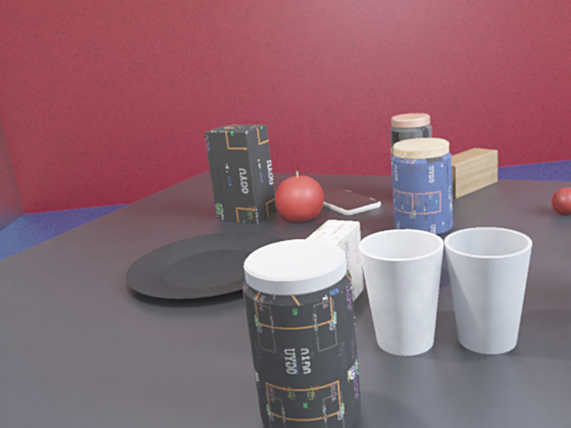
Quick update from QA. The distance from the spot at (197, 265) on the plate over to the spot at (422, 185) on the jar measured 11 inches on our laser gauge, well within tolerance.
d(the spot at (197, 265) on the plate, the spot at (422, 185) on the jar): 11 inches
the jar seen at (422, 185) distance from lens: 26.6 inches
